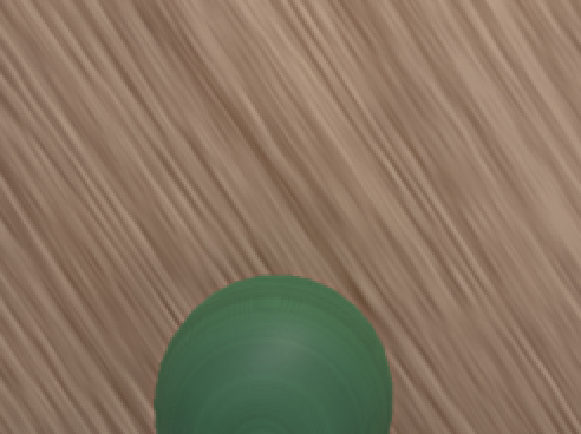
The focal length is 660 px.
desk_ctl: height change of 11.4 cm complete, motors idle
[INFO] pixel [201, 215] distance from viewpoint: 22.5 cm.
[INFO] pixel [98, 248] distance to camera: 22.9 cm.
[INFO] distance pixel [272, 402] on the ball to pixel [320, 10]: 12.1 cm.
